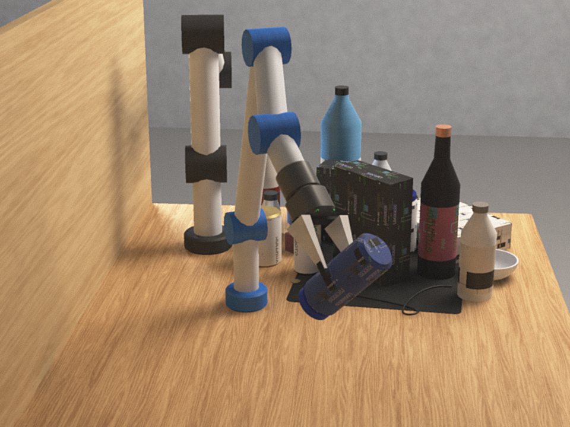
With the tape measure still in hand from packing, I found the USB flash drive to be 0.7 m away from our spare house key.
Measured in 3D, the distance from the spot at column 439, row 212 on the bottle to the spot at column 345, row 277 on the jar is 0.62 m.
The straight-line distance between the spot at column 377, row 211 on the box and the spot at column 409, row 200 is 0.07 m.
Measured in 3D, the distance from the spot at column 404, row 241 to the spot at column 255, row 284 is 0.31 m.
